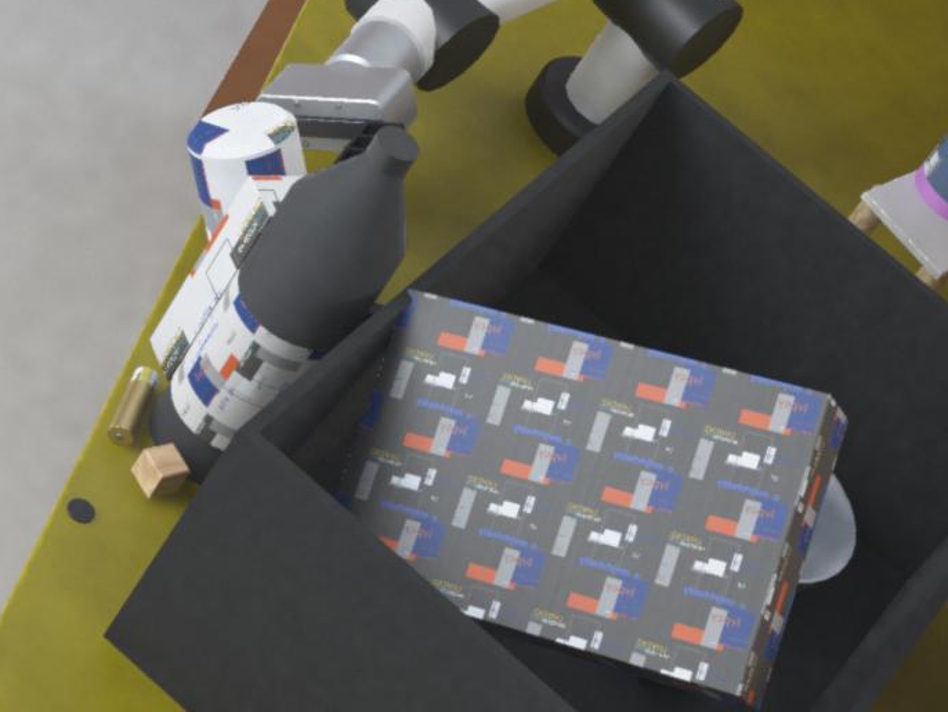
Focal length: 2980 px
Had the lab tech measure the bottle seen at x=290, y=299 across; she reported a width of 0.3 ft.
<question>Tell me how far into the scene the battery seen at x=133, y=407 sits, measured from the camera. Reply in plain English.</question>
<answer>Measured from the camera, the battery seen at x=133, y=407 is 7.5 ft away.</answer>
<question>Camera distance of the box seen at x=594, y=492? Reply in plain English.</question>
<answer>Along the camera's viewing axis, the box seen at x=594, y=492 is 6.8 ft out.</answer>
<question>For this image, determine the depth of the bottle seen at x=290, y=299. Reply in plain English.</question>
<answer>The depth at the bottle seen at x=290, y=299 is 7.1 ft.</answer>
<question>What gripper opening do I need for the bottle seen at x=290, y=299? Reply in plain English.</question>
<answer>The bottle seen at x=290, y=299 measures 0.3 ft across.</answer>
